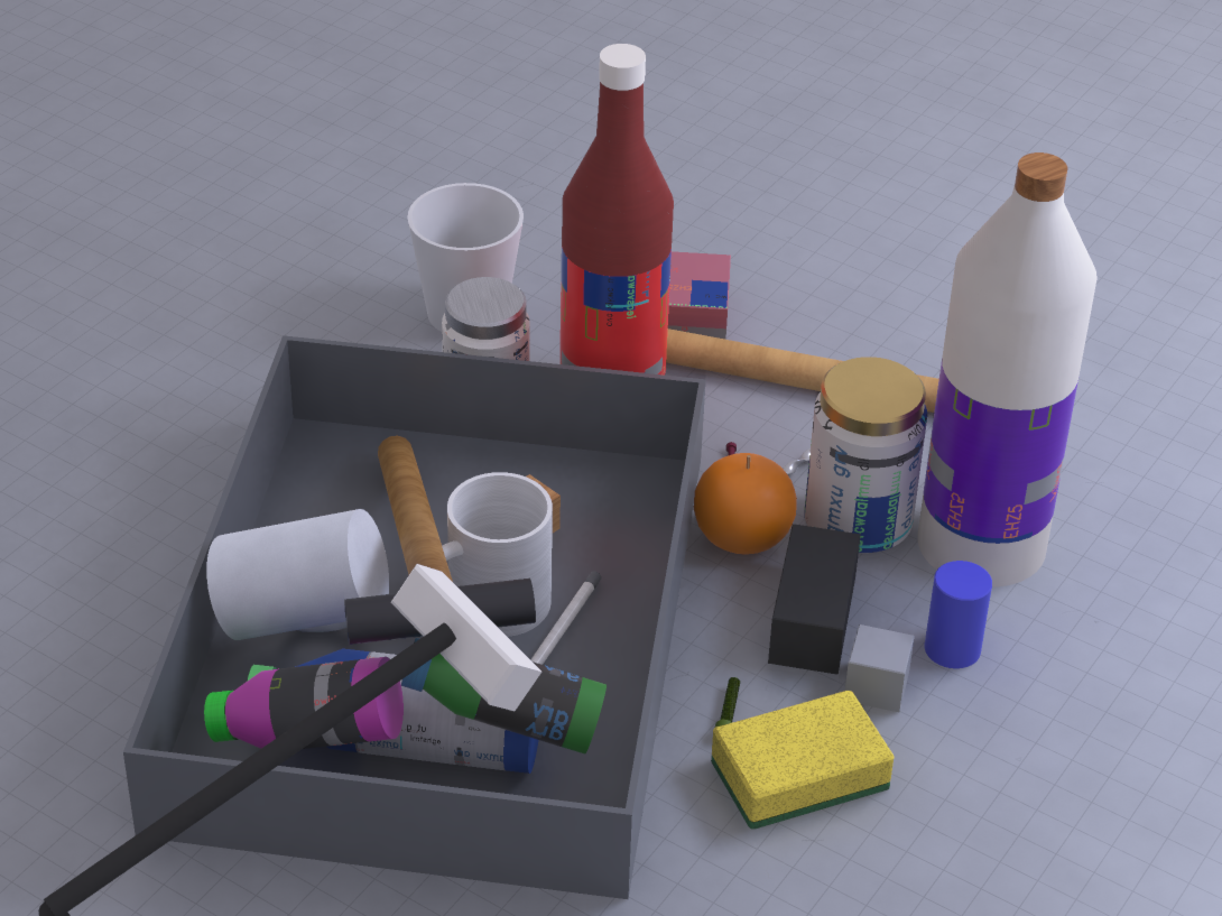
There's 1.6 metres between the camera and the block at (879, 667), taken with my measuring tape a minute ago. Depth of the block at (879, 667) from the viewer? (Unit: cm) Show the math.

Distance ≈ 160.0 cm, as given
There's nothing to calculate: the depth is 160.0 cm.
